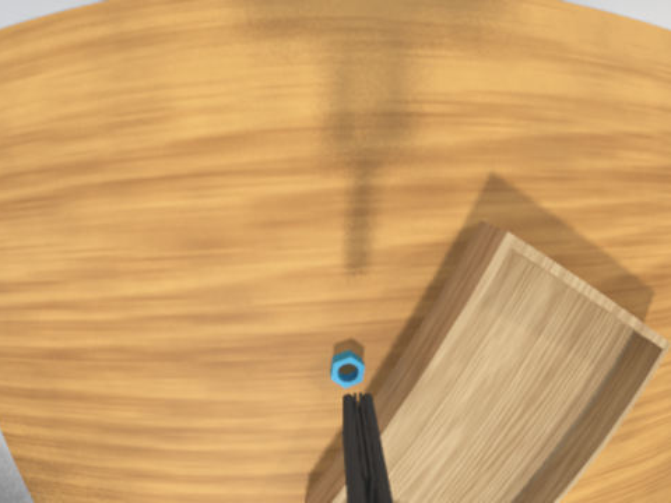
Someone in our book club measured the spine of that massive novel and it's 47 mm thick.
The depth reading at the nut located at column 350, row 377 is 176 mm.
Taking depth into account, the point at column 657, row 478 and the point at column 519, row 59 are 296 mm apart.
